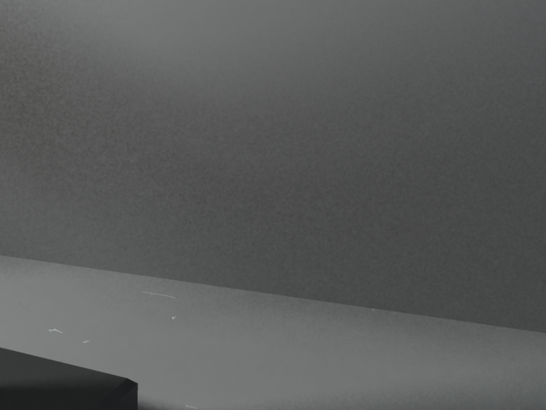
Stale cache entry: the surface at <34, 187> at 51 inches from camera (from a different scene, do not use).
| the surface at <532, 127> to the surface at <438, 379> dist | 3 inches. |
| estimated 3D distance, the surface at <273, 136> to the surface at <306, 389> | 4 inches. |
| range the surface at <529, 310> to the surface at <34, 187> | 7 inches. |
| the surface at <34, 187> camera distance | 14 inches. |
